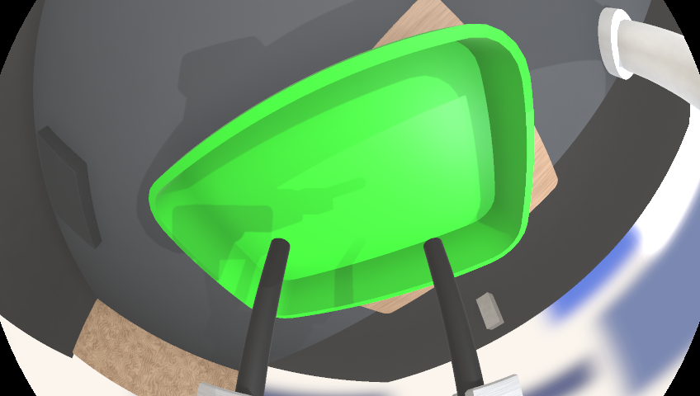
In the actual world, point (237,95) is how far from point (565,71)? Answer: 310 millimeters.
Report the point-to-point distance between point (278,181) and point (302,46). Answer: 115 millimeters.
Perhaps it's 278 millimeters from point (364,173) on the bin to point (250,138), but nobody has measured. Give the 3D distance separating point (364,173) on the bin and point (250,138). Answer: 100 millimeters.
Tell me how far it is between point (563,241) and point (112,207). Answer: 2825 millimeters.
